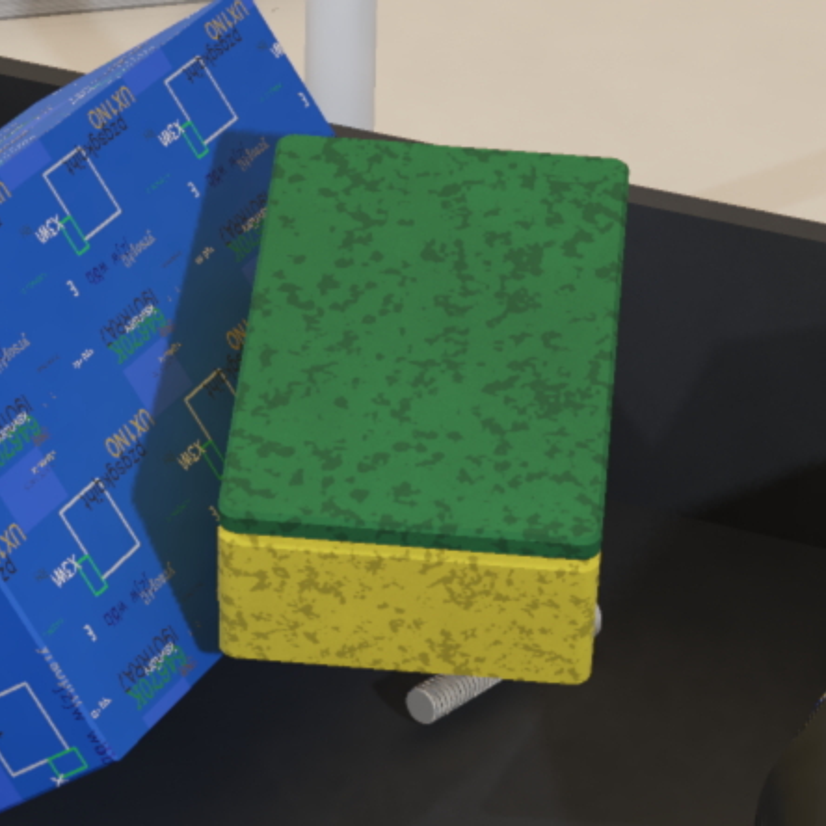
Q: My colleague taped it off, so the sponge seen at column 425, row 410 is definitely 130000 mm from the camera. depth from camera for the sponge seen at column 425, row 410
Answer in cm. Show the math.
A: 130000 mm can't be right, so I'll go by the picture.
Real size ≈ 6.9 cm
Edges: (238, 393), (609, 422)
Size in pixels = sqrt((609 - 238)^2 + (422 - 393)^2) = 372 px
Focal length ≈ 4380 px
Distance from the camera = focal length * real size / size in pixels = 4380 * 6.9 / 372 = 81.2 cm
